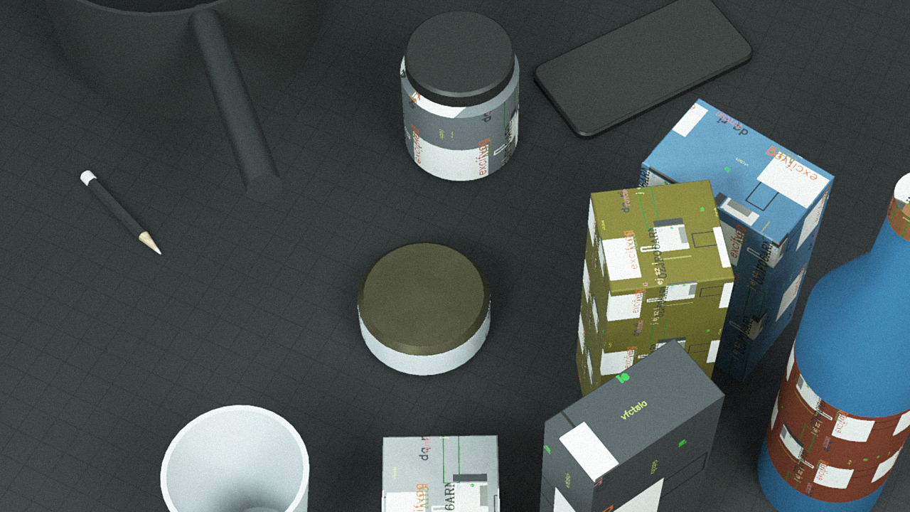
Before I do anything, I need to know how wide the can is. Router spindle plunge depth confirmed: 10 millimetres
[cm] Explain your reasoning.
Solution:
Depth ≈ 106.0 cm
Opposite edges: (358, 308), (490, 308)
Apparent span = 490 − 358 = 132 px
Focal length ≈ 1670 px
True span = depth × apparent span ÷ focal length = 106.0 × 132 ÷ 1670 = 8.4 cm
